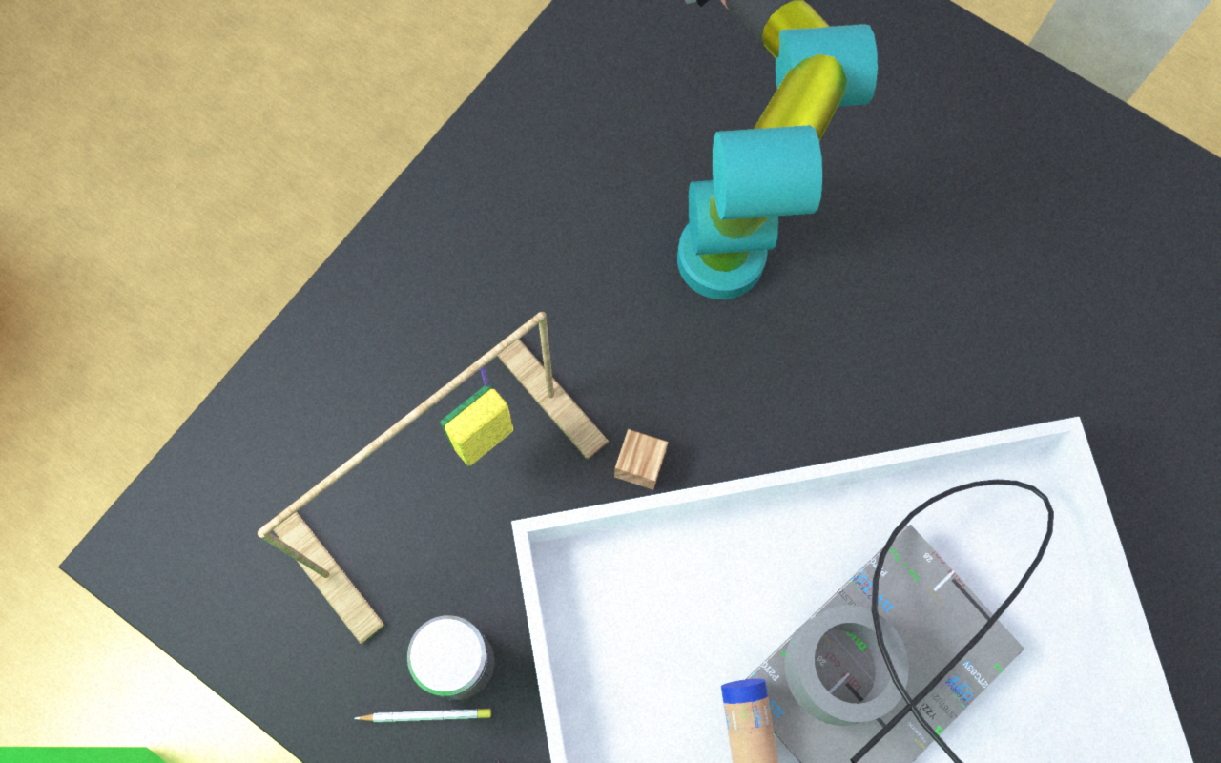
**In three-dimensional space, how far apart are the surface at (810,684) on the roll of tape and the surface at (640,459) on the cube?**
Measured point to point, the surface at (810,684) on the roll of tape and the surface at (640,459) on the cube are 0.285 m apart.

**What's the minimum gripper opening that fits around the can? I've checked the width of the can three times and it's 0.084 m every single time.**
The can has a width of 0.084 m.

